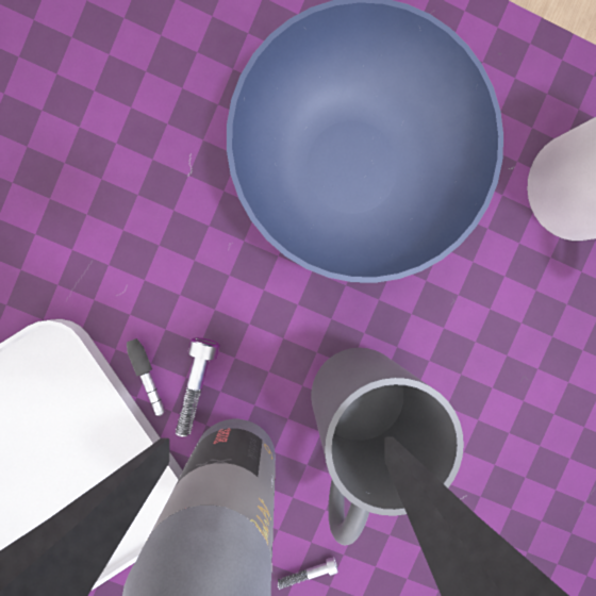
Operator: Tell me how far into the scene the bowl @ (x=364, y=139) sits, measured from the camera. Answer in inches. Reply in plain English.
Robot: Estimated at 8.9 inches.
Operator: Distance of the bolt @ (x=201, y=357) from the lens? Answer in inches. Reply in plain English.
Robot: 8.3 inches.
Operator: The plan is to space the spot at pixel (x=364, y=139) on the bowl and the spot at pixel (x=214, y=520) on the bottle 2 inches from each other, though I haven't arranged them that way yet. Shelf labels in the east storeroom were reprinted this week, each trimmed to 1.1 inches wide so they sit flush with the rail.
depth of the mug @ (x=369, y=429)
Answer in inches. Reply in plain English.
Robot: Roughly 9.2 inches.
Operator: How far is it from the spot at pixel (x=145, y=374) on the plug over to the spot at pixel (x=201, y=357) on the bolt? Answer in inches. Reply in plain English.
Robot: About 1.7 inches.
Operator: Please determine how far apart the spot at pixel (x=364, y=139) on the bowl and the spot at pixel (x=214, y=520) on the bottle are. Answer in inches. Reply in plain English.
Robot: They're about 9 inches apart.
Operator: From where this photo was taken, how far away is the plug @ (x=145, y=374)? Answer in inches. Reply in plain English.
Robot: The depth is 8.7 inches.
